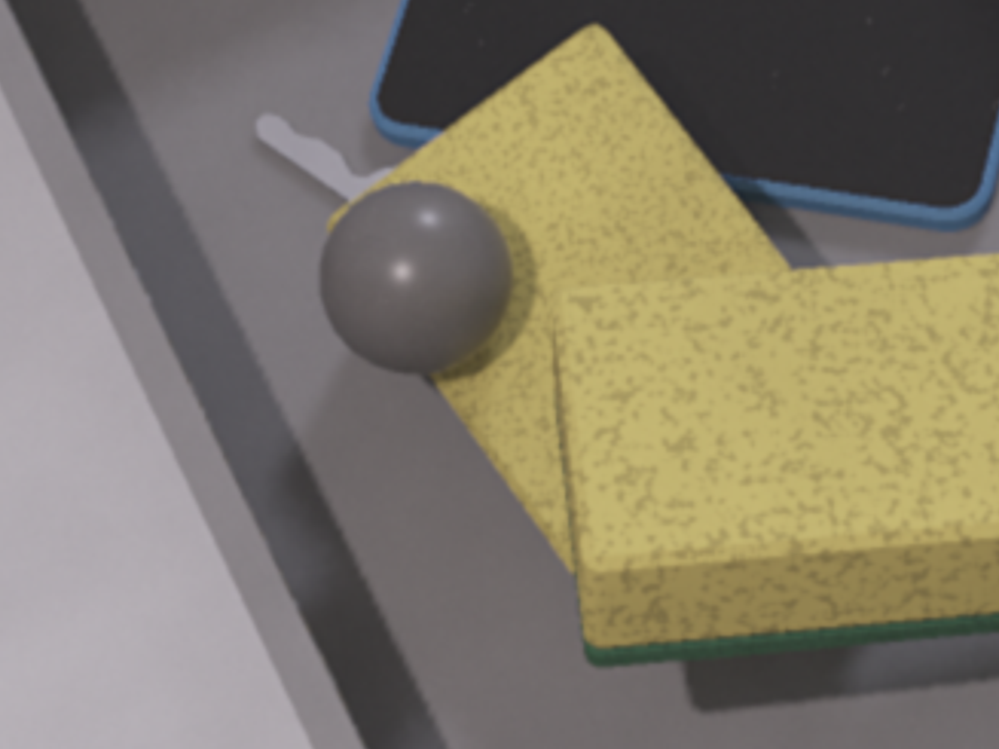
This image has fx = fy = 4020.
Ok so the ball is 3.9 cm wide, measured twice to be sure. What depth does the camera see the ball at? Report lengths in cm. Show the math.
Physical span ≈ 3.9 cm, as given
Opposite edges: (319, 278), (511, 278)
Span in the image = 511 − 319 = 192 px
Depth = focal length × physical span / span in the image = 4020 × 3.9 / 192 = 81.7 cm
